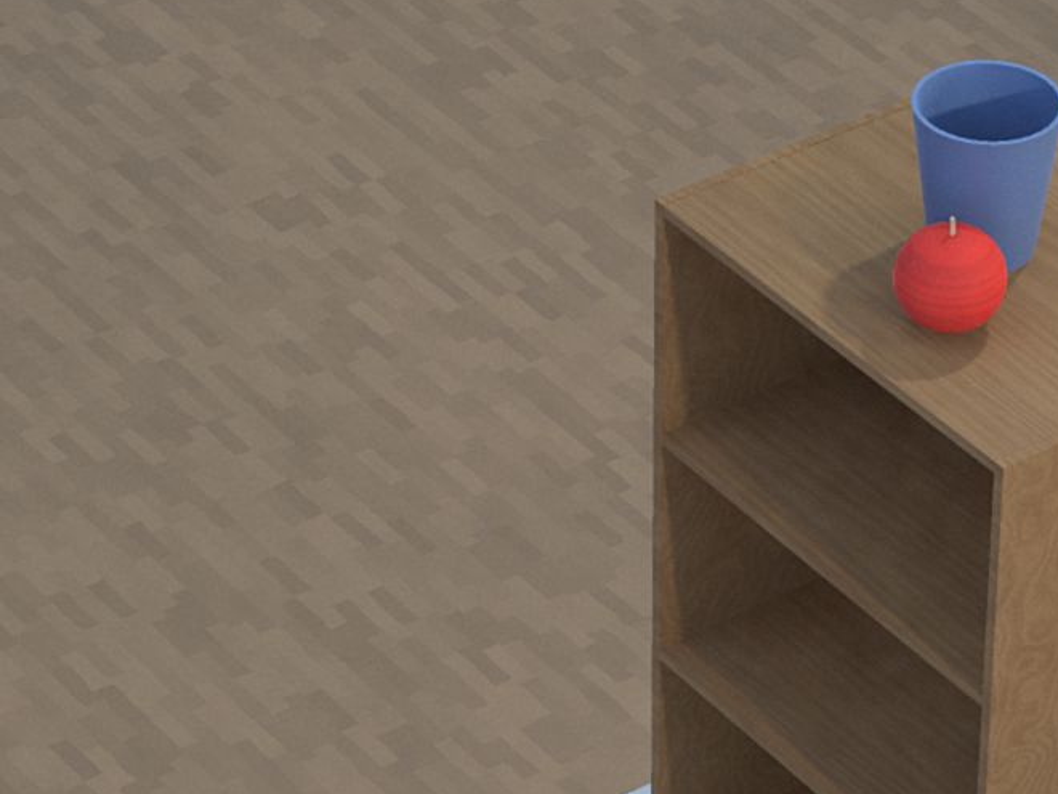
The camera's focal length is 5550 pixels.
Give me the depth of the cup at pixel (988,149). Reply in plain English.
The z-distance from the camera to the cup at pixel (988,149) is 2.93 m.

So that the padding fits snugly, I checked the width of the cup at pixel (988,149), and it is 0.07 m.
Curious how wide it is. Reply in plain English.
The physical width of the cup at pixel (988,149) comes out to 0.07 m.

